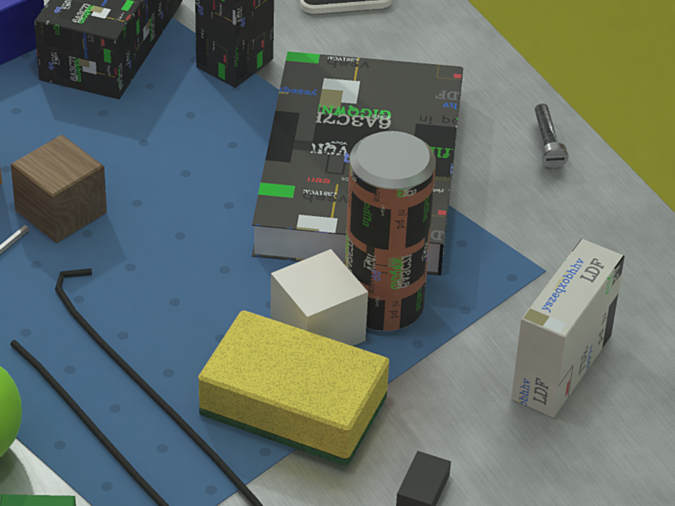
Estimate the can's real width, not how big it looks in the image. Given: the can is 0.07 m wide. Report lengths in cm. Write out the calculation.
Actual size ≈ 7.0 cm, as given
No estimate is needed, so the answer is 7.0 cm.
